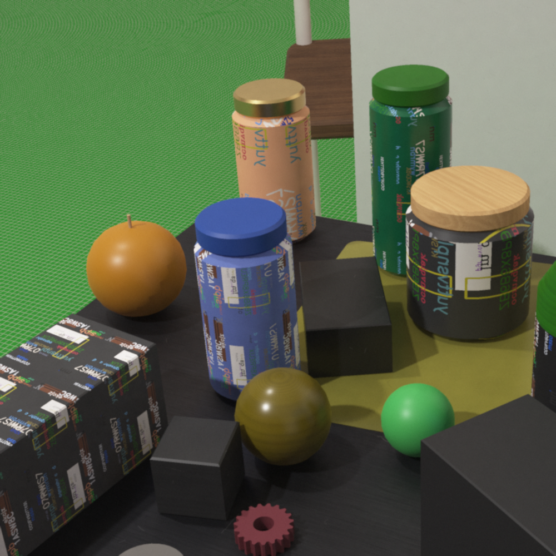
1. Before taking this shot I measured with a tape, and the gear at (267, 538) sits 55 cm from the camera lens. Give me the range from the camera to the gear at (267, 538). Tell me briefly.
55 cm from the camera.
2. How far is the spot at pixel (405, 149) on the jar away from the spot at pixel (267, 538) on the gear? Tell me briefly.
It comes to 31.6 cm.
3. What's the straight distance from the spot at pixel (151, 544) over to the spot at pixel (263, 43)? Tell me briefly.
I get 322.5 cm.
